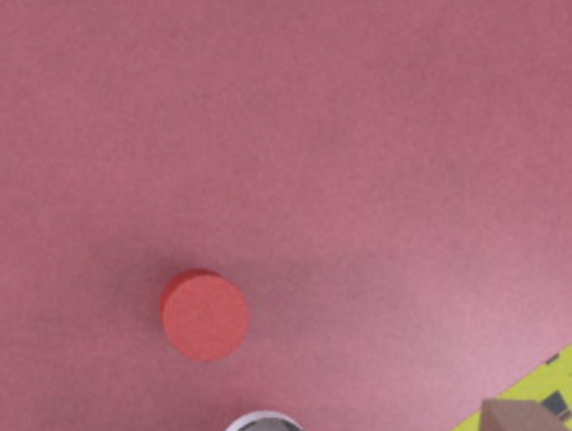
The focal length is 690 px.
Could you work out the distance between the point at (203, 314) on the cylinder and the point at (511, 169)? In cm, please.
22.8 cm

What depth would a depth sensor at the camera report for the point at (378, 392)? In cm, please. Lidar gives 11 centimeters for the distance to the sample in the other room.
44.2 cm

